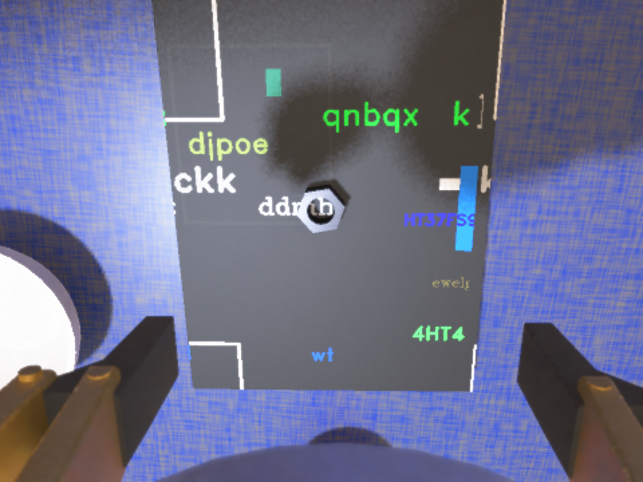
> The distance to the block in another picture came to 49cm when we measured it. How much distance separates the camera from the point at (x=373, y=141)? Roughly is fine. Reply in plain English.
The camera is separated from the point at (x=373, y=141) by 25cm.
